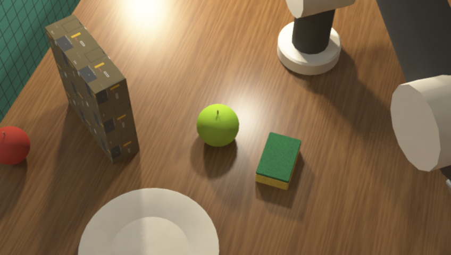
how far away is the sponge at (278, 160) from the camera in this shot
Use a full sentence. The depth of the sponge at (278, 160) is 1086mm.
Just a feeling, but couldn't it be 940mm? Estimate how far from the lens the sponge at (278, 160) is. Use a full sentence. The scene depth at the sponge at (278, 160) is 1086mm.
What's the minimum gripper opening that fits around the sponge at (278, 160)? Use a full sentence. The sponge at (278, 160) has a width of 59mm.
